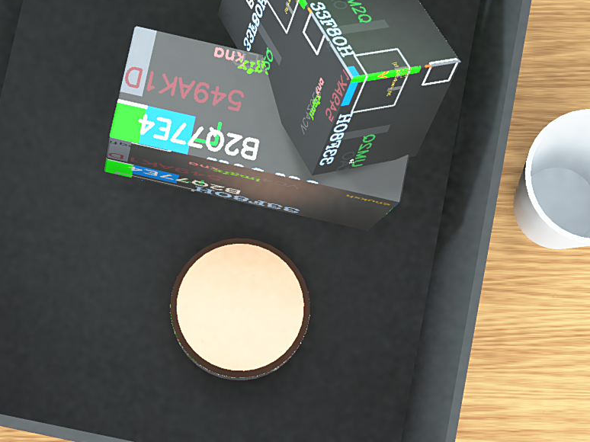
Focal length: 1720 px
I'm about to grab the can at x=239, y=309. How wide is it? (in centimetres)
8.4 cm.

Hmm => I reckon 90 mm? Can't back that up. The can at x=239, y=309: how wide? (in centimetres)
8.4 cm.

